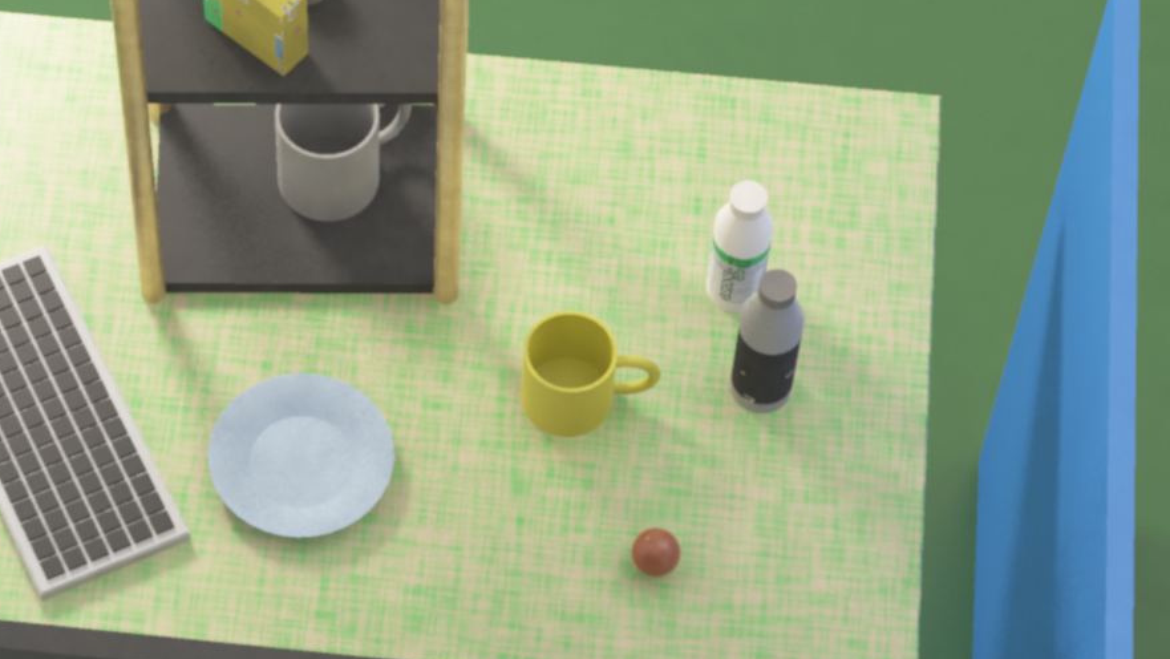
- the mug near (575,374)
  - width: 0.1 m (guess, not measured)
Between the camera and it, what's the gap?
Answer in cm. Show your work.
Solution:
Actual span ≈ 9.1 cm
Opposite edges: (523, 406), (613, 341)
Span in pixels = √((613 − 523)² + (406 − 341)²) = 111 px
Focal length ≈ 3820 px
Distance = focal length × actual span ÷ span in pixels = 3820 × 9.1 ÷ 111 = 313.2 cm
